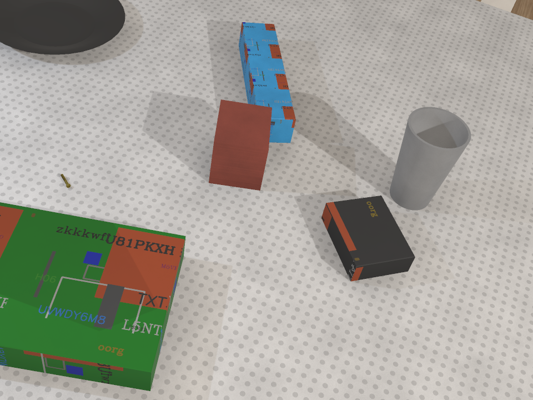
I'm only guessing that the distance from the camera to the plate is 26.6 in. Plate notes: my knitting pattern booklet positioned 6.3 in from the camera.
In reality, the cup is 2.4 in wide.
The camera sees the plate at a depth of 36.8 in.
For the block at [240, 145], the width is 2.4 in.
